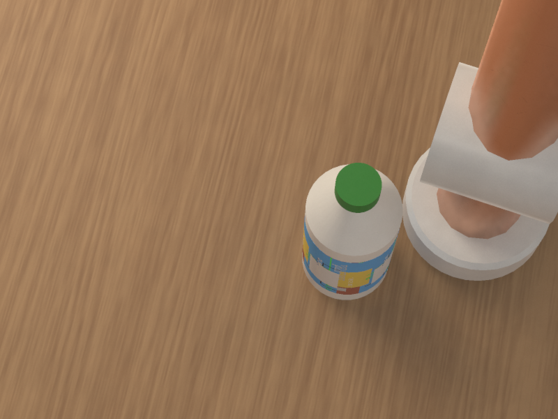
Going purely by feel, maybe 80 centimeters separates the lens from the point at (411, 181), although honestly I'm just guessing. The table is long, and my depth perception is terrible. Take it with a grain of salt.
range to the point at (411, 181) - 94 centimeters
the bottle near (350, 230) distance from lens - 83 centimeters
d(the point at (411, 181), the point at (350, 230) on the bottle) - 13 centimeters
